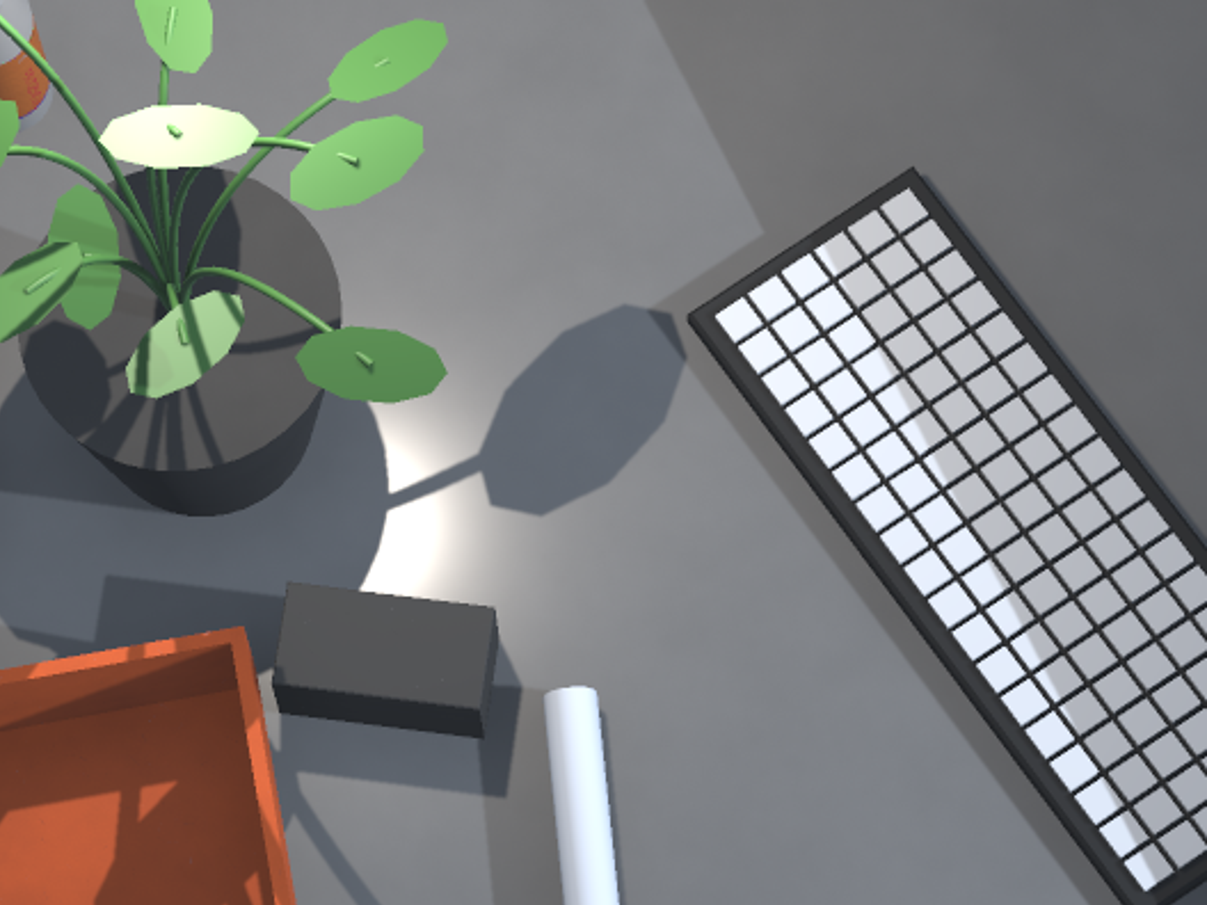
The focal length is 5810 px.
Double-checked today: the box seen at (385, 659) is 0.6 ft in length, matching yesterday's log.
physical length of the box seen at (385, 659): 0.6 ft
